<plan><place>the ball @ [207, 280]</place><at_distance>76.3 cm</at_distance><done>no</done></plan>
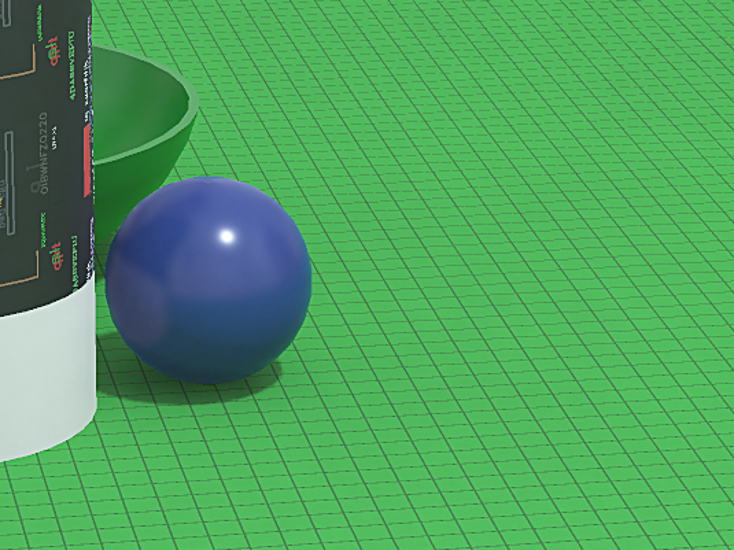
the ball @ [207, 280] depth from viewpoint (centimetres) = 103.6
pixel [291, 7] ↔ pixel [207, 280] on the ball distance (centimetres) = 40.8
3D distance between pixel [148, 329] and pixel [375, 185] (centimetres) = 20.4
